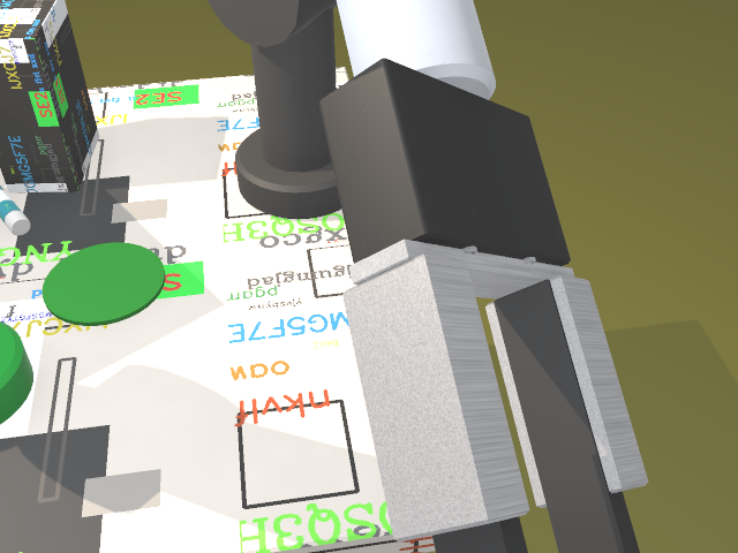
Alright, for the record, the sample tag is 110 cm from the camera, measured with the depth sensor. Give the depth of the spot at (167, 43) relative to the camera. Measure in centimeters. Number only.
235.2
